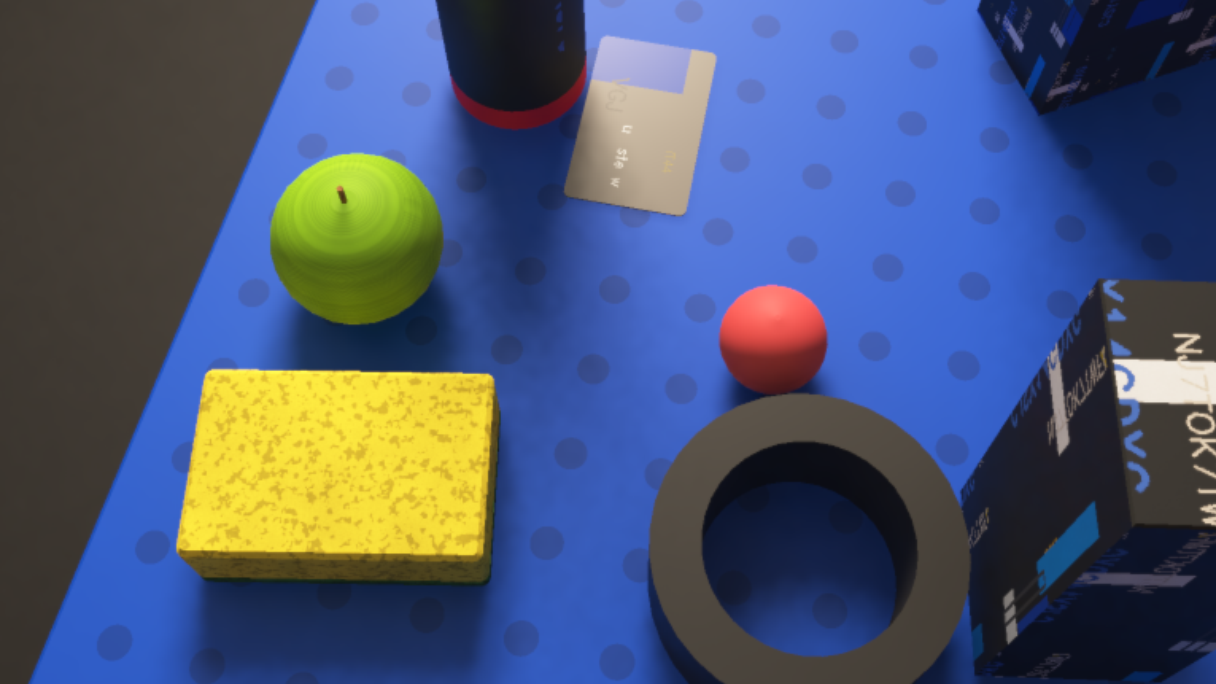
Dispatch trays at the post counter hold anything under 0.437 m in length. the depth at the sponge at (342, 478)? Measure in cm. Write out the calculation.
Physical span ≈ 7.7 cm
Edge pixels: (336, 582), (340, 372)
Span in the image = √((340 - 336)² + (582 - 372)²) = 210 px
Focal length ≈ 1470 px
Depth = focal length · physical span / span in the image = 1470 · 7.7 / 210 = 53.9 cm
